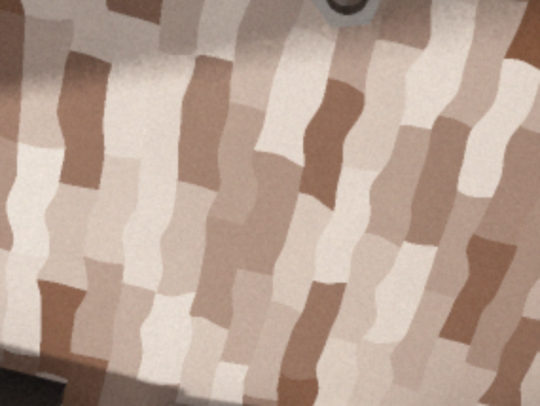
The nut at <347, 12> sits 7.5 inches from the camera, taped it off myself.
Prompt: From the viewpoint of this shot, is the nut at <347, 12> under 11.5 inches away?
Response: yes

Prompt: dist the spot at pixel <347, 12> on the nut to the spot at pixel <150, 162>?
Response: 2.5 inches

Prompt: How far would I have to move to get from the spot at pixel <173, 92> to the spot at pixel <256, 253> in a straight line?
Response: 1.9 inches

